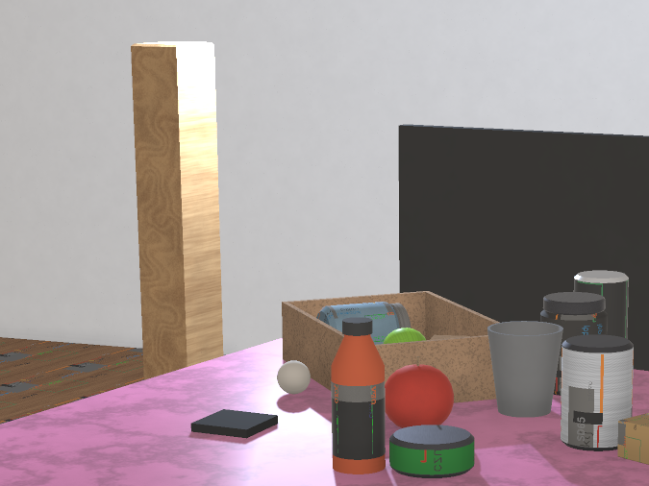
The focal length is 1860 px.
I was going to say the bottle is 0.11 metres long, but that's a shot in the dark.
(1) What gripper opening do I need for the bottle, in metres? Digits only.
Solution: 0.05
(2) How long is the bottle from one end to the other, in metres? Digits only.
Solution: 0.16
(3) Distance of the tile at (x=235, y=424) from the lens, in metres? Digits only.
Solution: 2.01
